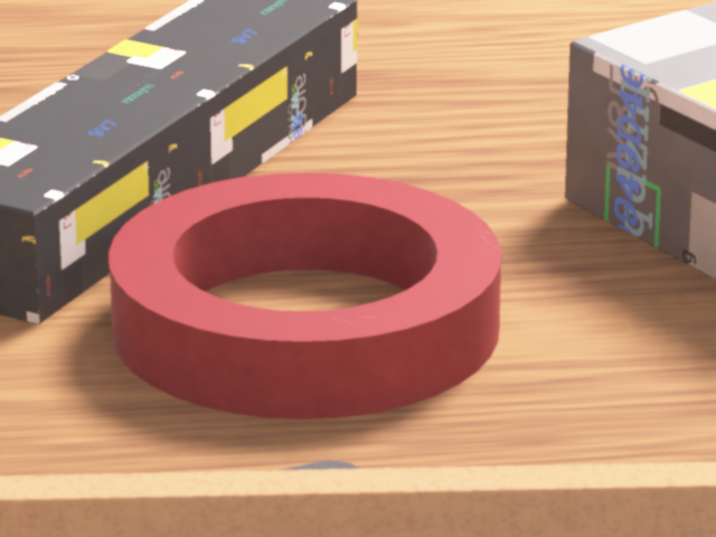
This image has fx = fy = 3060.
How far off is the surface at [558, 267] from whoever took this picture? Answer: ~0.924 m
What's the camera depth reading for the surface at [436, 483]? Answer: ~0.564 m
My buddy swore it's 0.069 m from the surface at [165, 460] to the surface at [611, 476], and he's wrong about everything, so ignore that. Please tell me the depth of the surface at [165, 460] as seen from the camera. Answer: ~0.817 m
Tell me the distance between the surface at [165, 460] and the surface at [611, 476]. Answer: ~0.269 m
